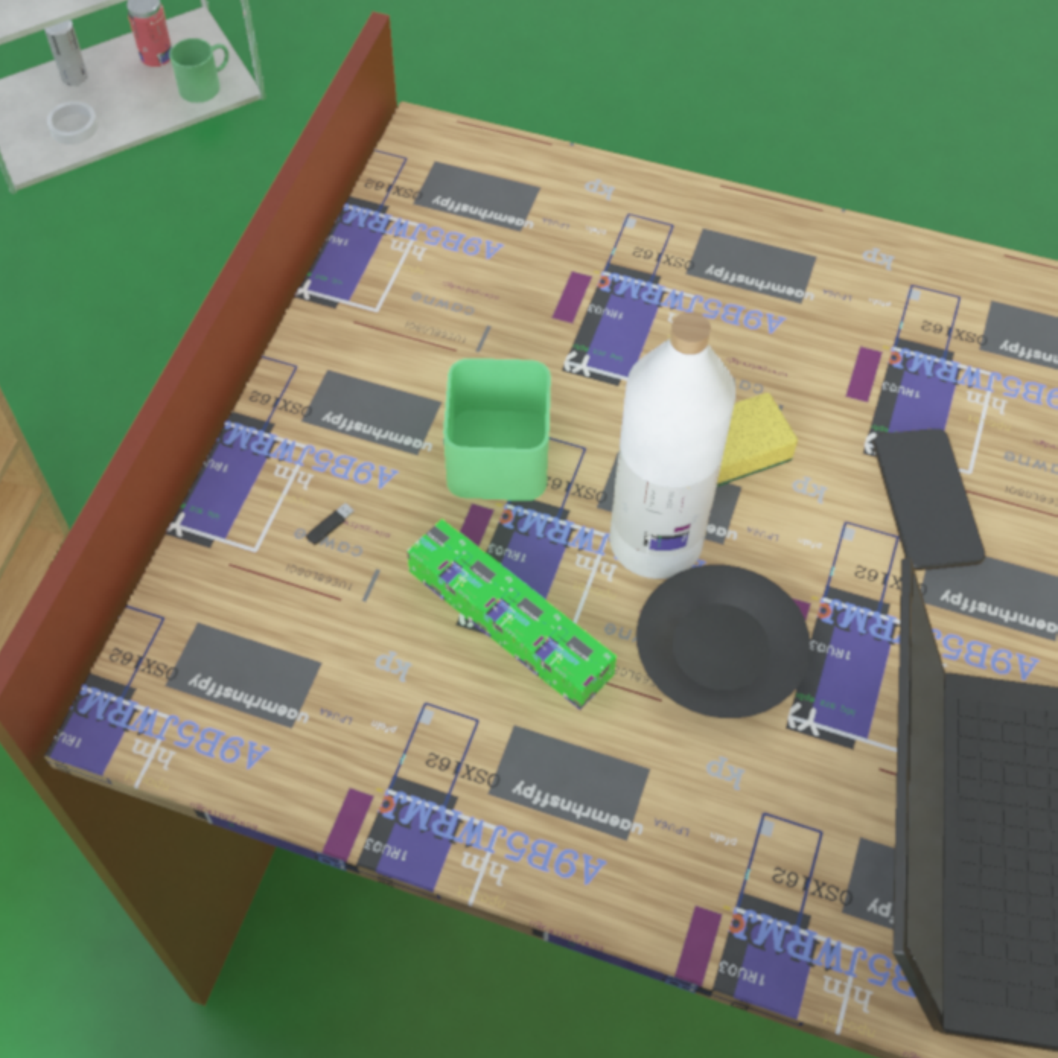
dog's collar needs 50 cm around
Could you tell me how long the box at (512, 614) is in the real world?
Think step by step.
Distance ≈ 132.6 cm
Edge pixels: (421, 539), (602, 686)
Apparent size = √((602 − 421)² + (686 − 539)²) = 233 px
Focal length ≈ 1480 px
True size = distance × apparent size / focal length = 132.6 × 233 / 1480 = 20.9 cm
